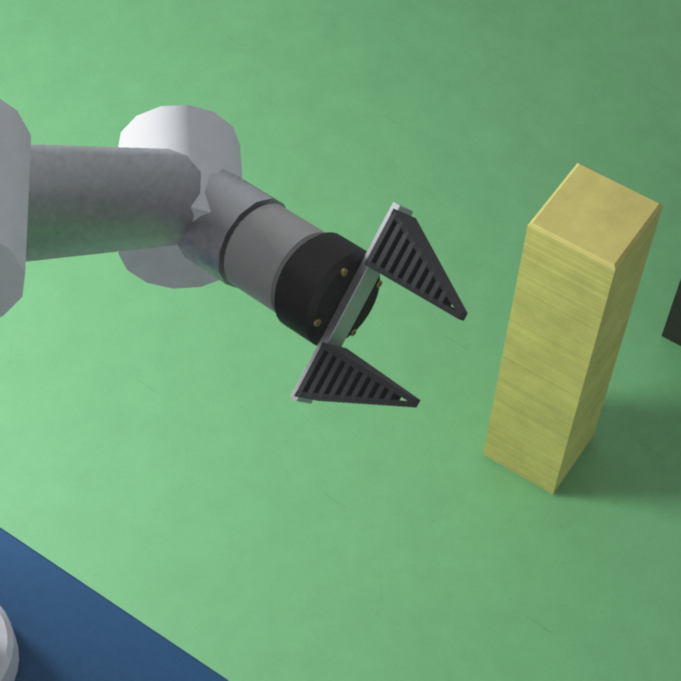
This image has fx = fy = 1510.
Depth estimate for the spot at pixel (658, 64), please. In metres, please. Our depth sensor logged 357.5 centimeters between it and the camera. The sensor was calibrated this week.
3.575

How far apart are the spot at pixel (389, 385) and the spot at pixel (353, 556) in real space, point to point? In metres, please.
1.64

